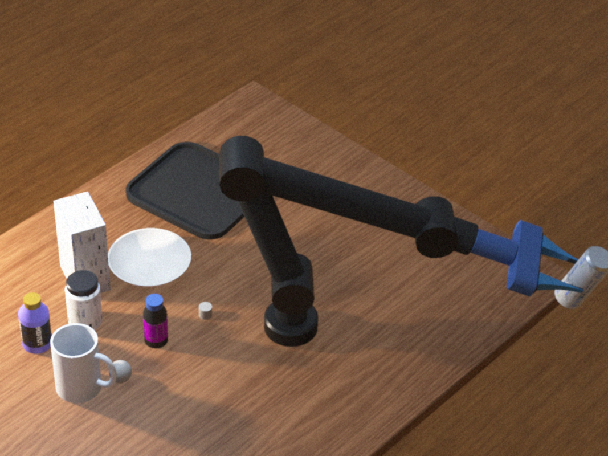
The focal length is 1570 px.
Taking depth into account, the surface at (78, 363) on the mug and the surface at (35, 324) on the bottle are 0.14 metres apart.
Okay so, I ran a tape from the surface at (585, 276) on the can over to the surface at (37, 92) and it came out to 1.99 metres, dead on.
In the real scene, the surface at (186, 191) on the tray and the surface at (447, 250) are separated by 0.57 metres, point to point.
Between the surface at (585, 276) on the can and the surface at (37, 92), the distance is 1.99 metres.
